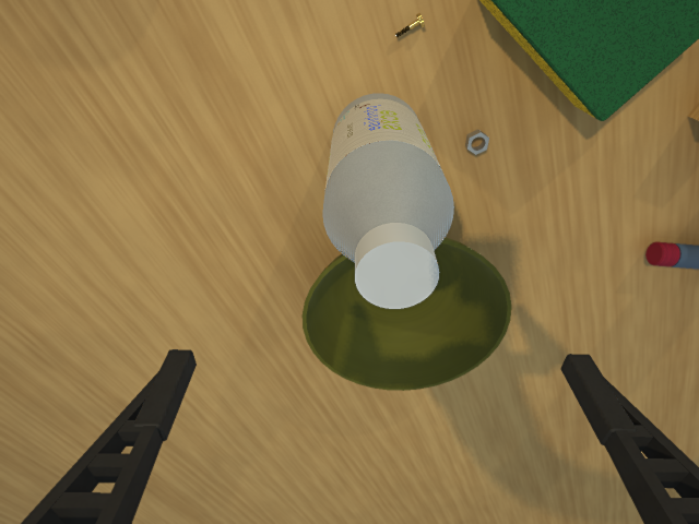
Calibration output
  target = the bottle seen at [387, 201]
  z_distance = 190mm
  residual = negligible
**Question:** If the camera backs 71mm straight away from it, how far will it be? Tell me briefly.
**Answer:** That comes to 261mm.

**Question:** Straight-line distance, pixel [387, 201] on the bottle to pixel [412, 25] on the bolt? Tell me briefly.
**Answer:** Straight line: 160mm.

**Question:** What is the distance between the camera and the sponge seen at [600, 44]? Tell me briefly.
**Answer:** The camera is 251mm from the sponge seen at [600, 44].

